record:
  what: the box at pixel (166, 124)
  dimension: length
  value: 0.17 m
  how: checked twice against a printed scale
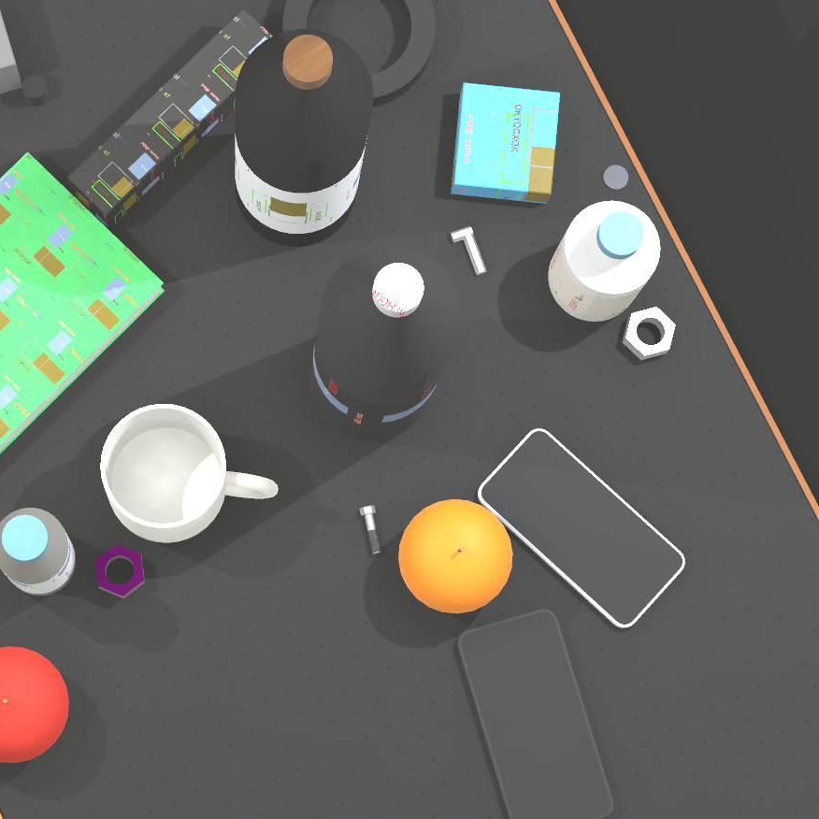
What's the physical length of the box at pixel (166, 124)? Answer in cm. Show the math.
Physical size = 17.0 cm (your figure)
There's nothing to calculate: the length is 17.0 cm.
